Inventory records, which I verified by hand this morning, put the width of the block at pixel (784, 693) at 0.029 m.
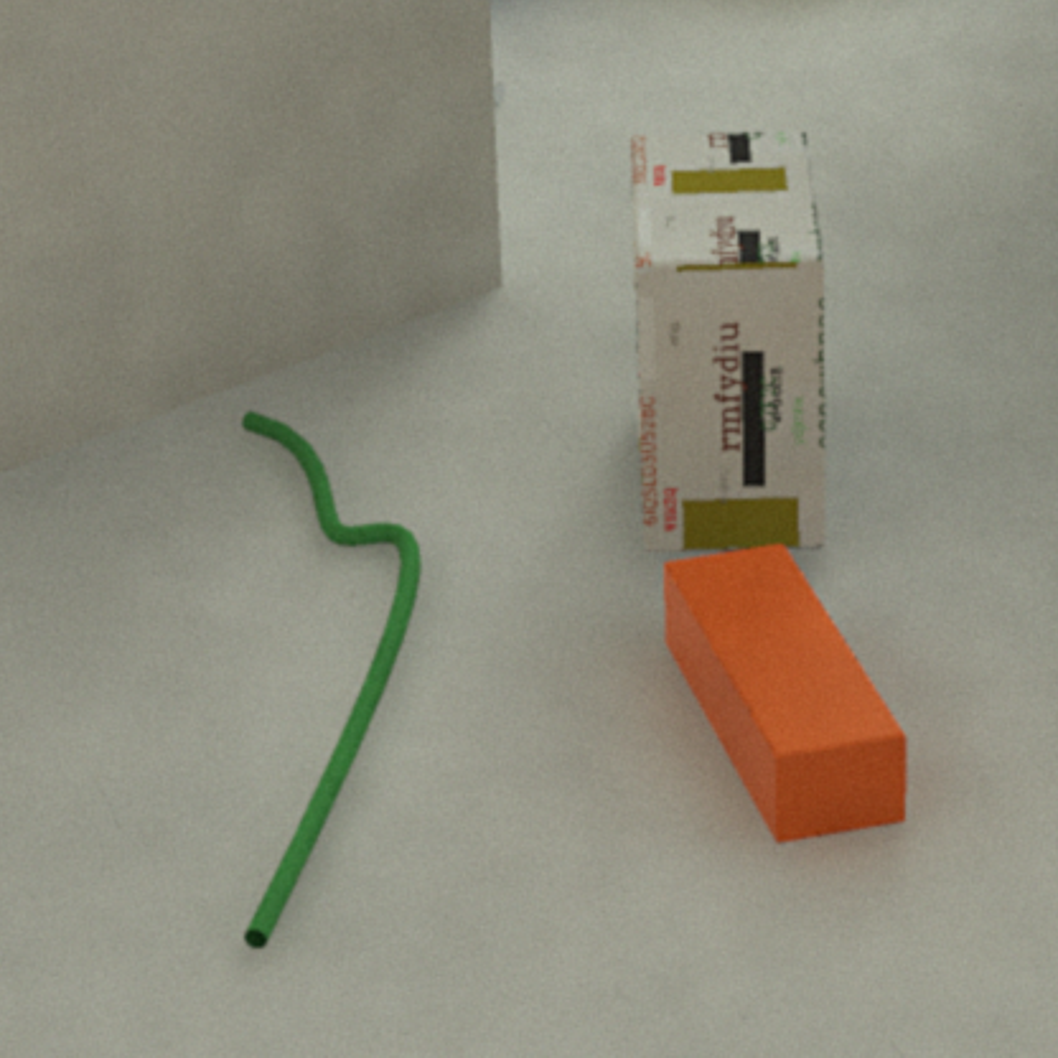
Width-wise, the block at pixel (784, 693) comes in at 0.029 m.
